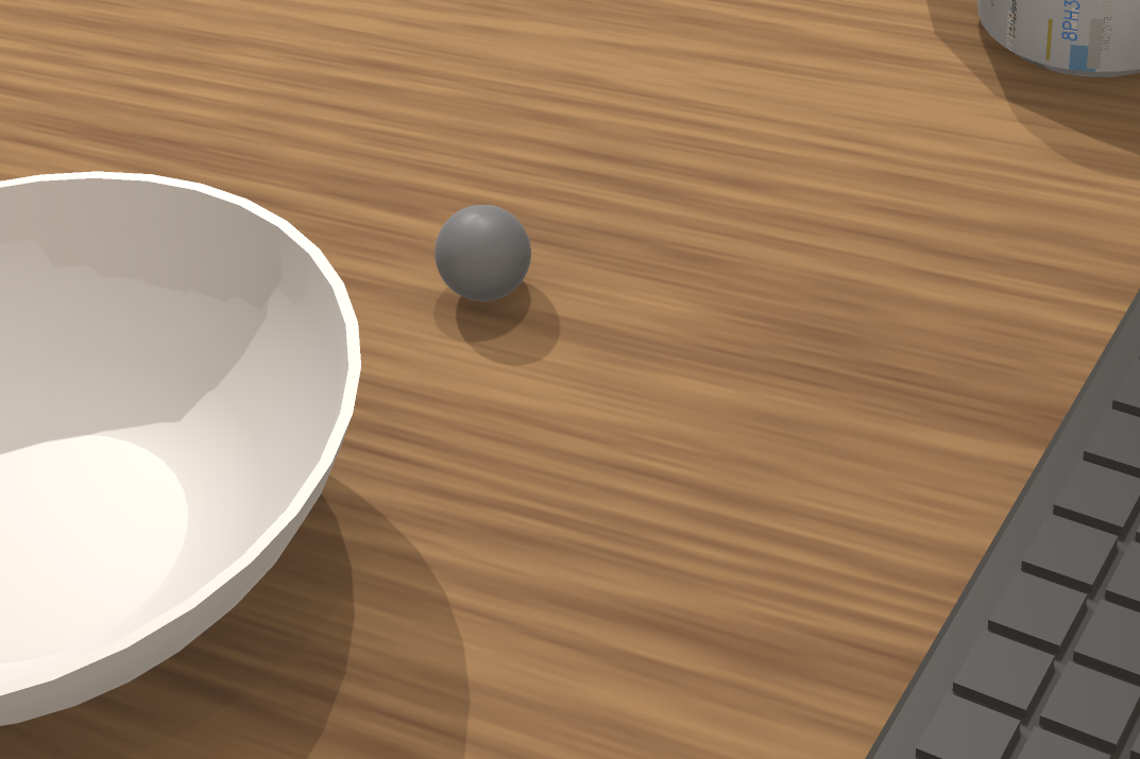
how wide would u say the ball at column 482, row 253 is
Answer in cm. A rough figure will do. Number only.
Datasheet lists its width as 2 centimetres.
2
